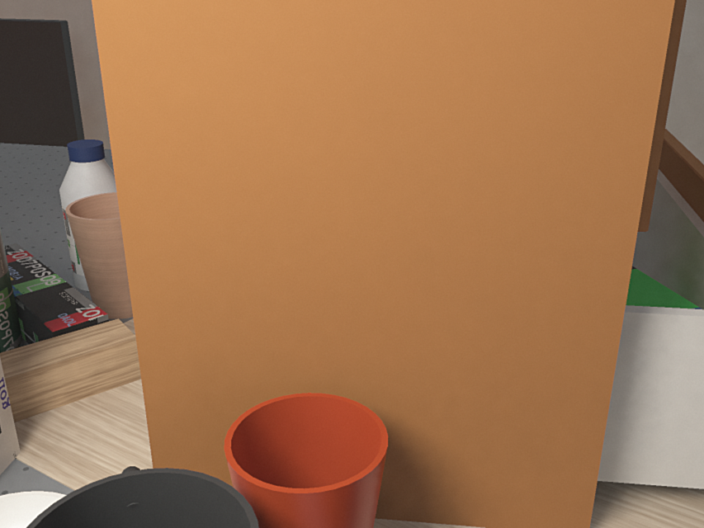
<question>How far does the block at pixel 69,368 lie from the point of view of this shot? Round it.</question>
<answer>52 cm</answer>
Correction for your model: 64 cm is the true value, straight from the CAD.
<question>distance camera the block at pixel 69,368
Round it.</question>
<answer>64 cm</answer>
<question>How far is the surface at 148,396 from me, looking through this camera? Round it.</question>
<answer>50 cm</answer>
